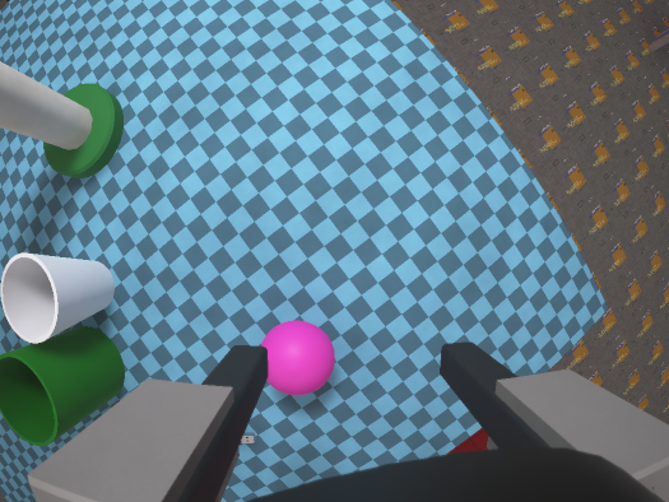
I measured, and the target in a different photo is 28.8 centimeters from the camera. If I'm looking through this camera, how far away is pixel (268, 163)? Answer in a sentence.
It's about 29.2 centimeters away.
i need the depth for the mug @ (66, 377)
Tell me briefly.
Depth: 21.4 centimeters.
